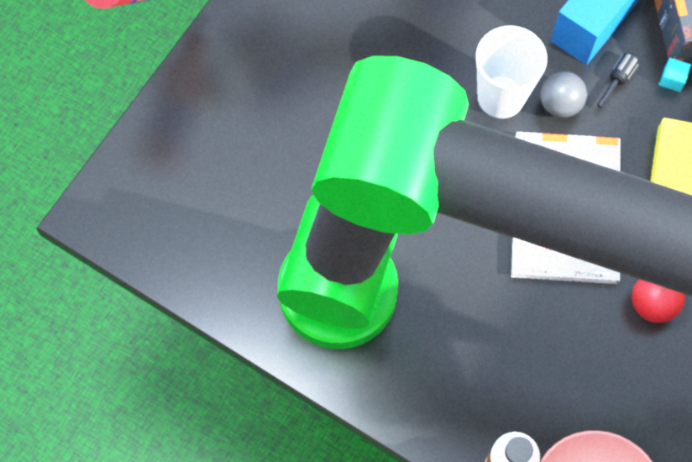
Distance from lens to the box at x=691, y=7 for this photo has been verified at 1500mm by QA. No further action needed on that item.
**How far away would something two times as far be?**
Going by the figure you gave, it's 3000mm.

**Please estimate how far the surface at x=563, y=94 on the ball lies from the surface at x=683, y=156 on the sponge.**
I get 149mm.

